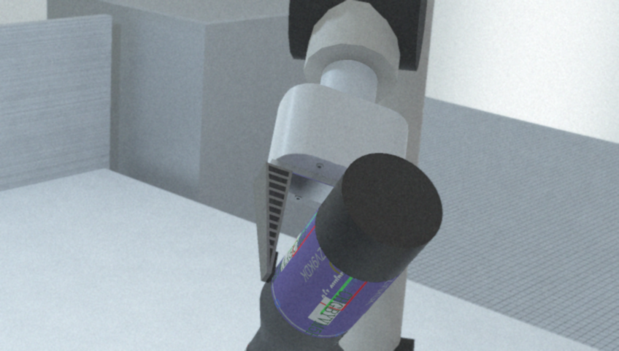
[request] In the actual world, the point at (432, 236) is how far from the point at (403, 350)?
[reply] 56.7cm
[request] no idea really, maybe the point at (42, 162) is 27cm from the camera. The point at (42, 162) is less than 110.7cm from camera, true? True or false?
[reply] false
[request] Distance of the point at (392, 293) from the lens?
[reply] 113.1cm
